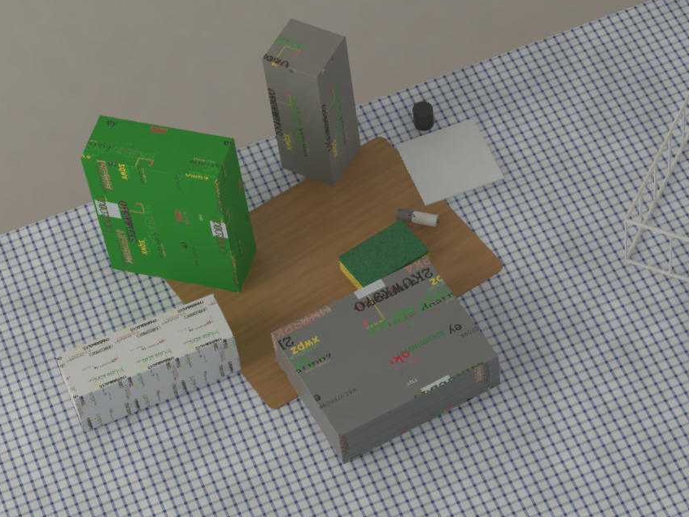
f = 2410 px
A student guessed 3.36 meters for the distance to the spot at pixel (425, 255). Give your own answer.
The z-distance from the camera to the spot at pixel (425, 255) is 2.81 meters.
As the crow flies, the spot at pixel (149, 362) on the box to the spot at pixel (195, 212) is 0.18 meters.
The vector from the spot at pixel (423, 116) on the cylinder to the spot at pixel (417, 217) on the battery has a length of 0.15 meters.
